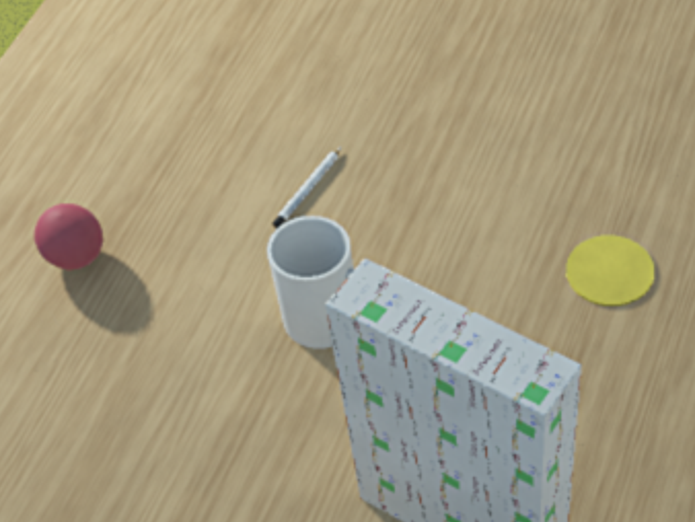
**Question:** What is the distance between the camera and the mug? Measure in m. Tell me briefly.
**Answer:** 1.35 meters or so.

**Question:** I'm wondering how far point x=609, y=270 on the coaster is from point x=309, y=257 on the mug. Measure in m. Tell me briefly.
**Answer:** Roughly 0.3 meters.

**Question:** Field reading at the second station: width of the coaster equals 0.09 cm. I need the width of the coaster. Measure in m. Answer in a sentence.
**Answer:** 0.09 cm can't be right. It looks like about 0.09 meters.

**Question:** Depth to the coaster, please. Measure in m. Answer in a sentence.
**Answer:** It's about 1.41 meters away.

